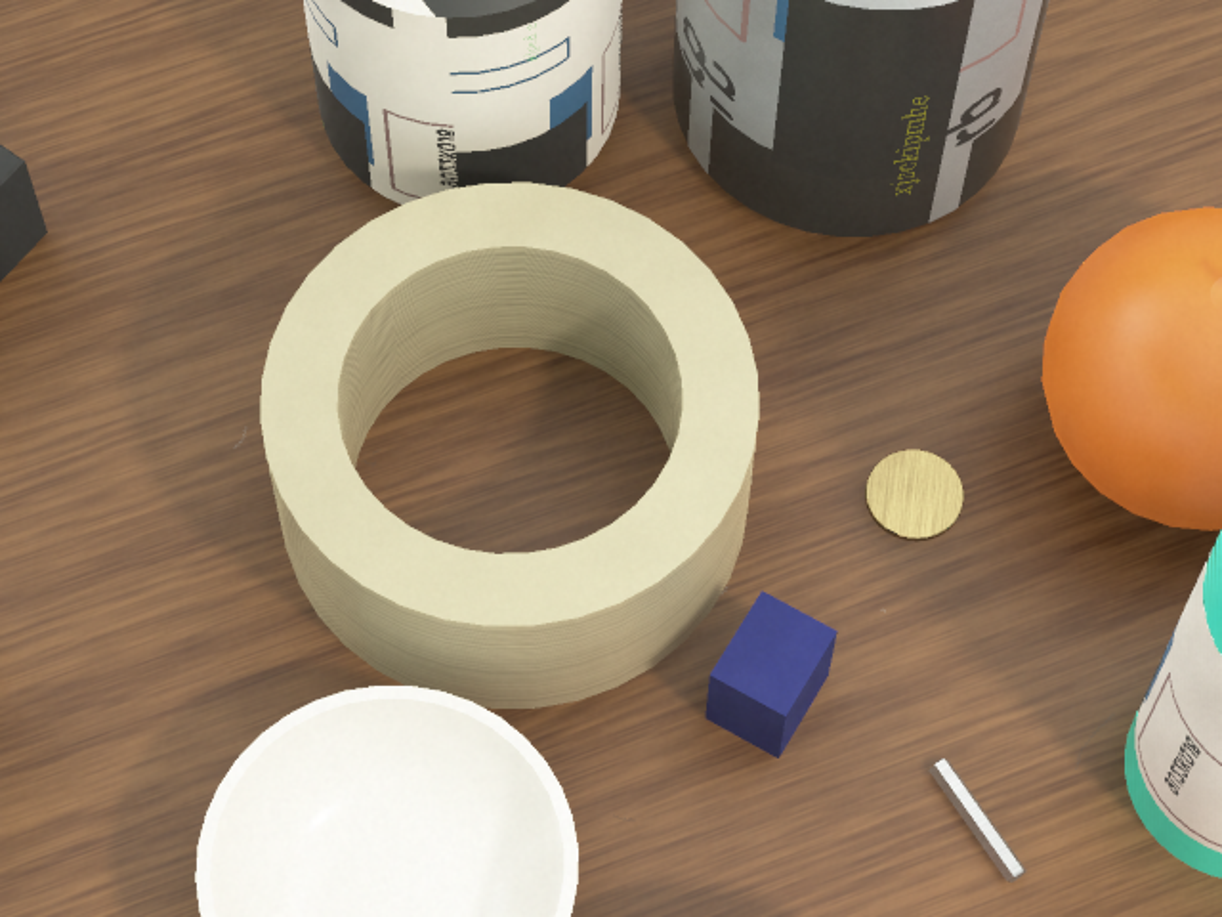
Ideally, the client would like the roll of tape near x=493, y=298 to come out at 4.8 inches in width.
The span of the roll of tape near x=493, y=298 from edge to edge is 4.2 inches.
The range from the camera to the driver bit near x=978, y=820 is 25.8 inches.
